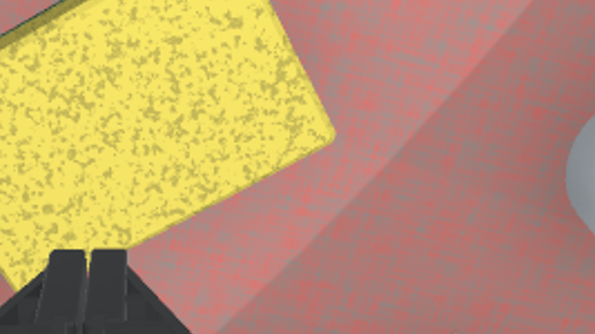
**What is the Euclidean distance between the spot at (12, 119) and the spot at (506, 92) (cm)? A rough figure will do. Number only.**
17

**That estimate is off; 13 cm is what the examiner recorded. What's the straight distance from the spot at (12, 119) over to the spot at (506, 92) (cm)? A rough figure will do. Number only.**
13

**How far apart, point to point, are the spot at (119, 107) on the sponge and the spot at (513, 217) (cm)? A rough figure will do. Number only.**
12

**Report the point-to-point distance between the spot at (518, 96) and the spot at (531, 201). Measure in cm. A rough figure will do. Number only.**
3

